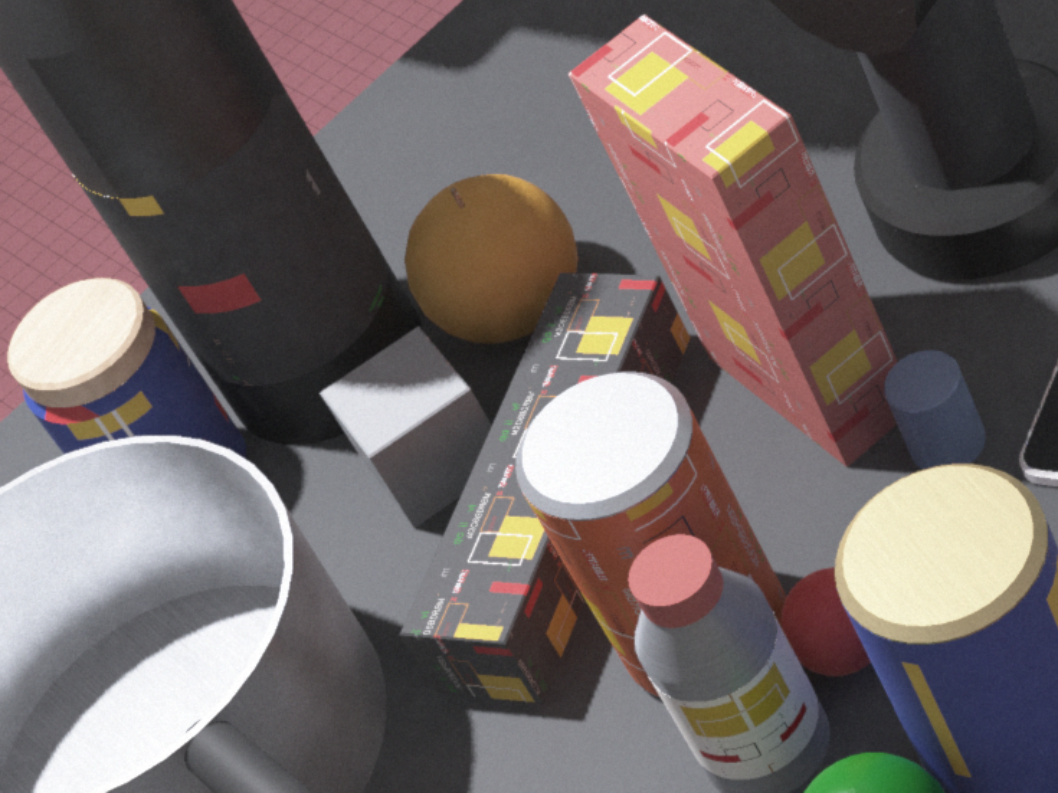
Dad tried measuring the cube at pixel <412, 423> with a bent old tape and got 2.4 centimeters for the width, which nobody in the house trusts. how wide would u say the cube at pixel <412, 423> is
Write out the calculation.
Depth ≈ 125.3 cm
Edges: (364, 462), (470, 389)
Apparent size = √((470 - 364)² + (462 - 389)²) = 129 px
Focal length ≈ 3170 px
True size = depth × apparent size / focal length = 125.3 × 129 / 3170 = 5.1 cm
